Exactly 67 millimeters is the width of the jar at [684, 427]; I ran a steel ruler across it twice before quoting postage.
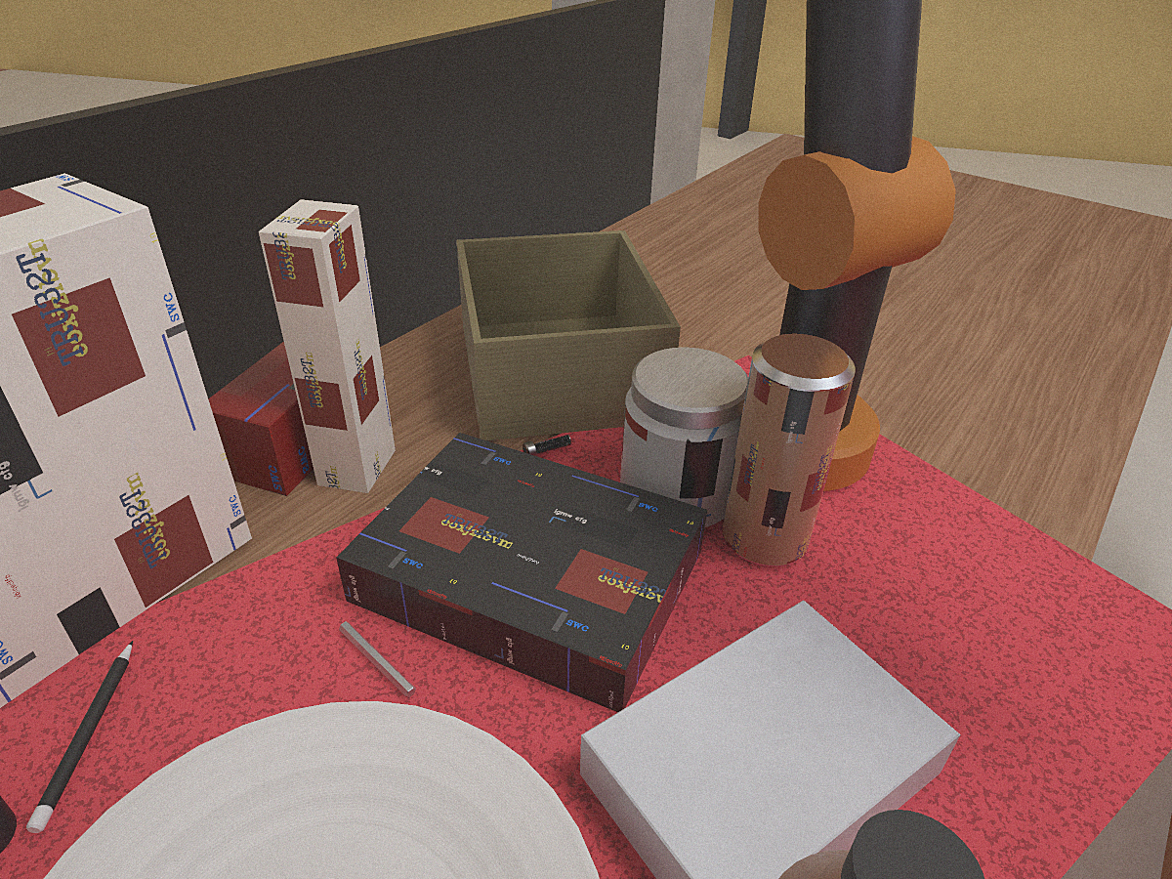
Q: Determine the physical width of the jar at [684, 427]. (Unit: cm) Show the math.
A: Actual size = 6.7 cm (as stated)
Answer: 6.7 cm
